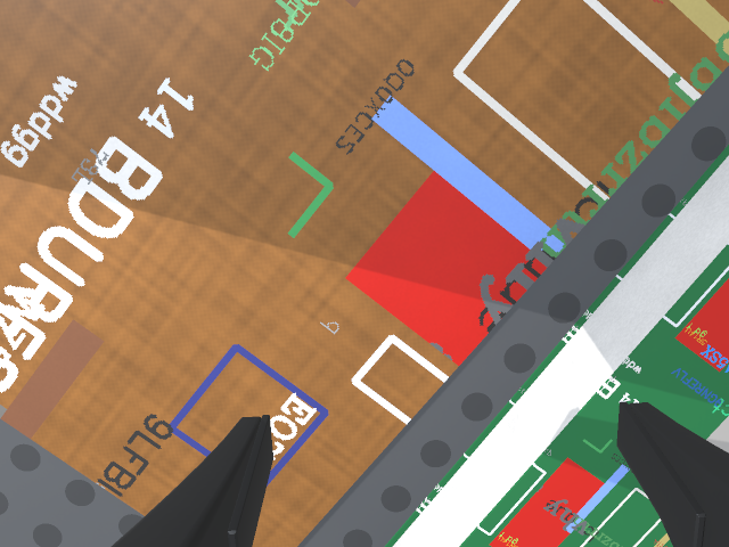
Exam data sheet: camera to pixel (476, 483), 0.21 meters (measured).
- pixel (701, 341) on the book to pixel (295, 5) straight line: 0.13 meters.
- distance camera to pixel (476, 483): 0.21 meters.
